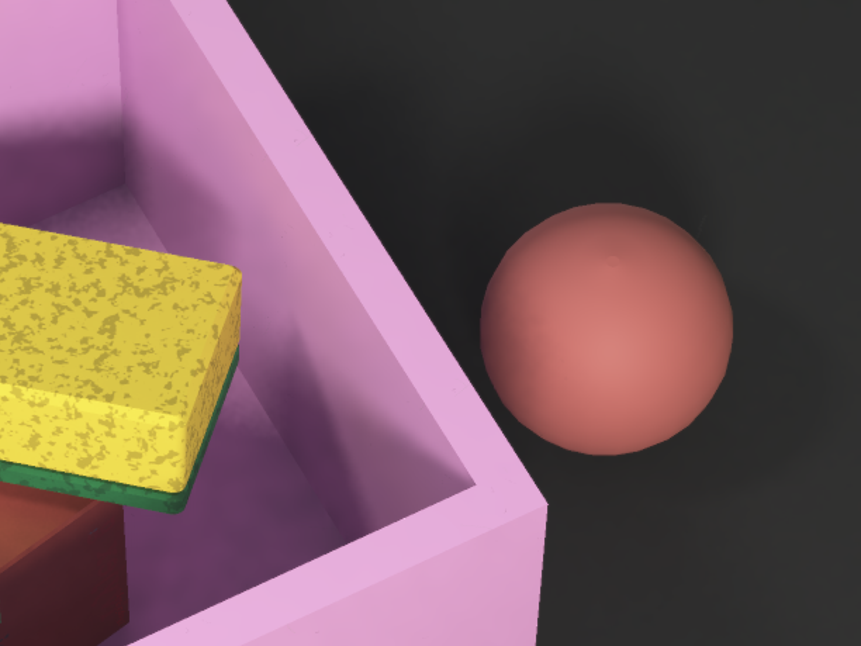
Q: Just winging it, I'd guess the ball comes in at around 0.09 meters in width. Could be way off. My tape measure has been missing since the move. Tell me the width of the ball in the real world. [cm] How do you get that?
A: Depth ~ 125.4 cm
Endpoints: (517, 418), (694, 241)
Size in pixels = sqrt((694 - 517)**2 + (418 - 241)**2) = 250 px
Focal length ~ 5210 px
Physical size = depth * size in pixels / focal length = 125.4 * 250 / 5210 = 6.0 cm
